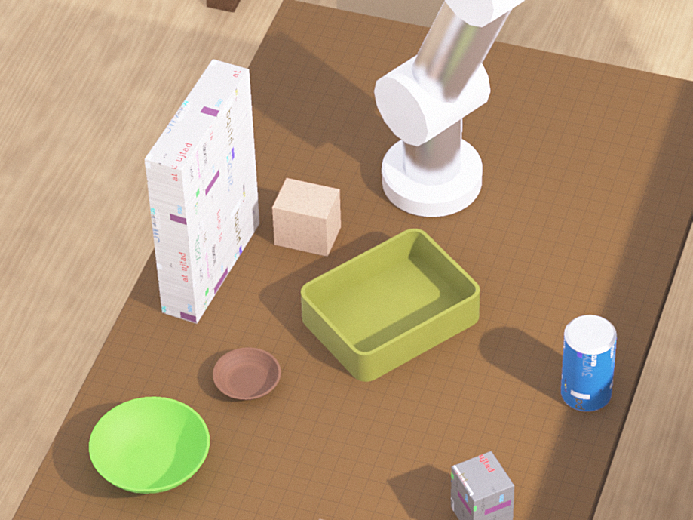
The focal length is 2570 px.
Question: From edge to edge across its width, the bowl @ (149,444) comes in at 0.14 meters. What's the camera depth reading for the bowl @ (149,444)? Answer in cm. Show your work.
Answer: Actual size ≈ 14.0 cm (given)
Edge pixels: (89, 445), (208, 445)
Size in pixels = 208 - 89 = 119 px
Distance = focal length * actual size / size in pixels = 2570 * 14.0 / 119 = 302.4 cm
